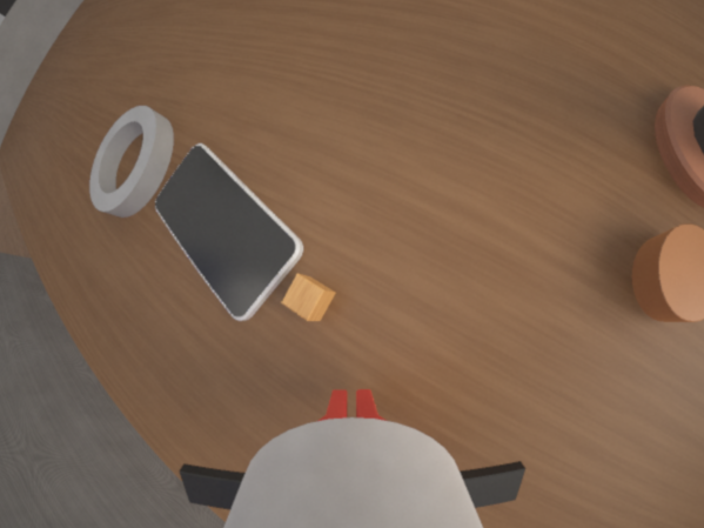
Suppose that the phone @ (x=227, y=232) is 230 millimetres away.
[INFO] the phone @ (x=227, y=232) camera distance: 230 millimetres
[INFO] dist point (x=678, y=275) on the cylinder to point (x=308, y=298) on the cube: 204 millimetres
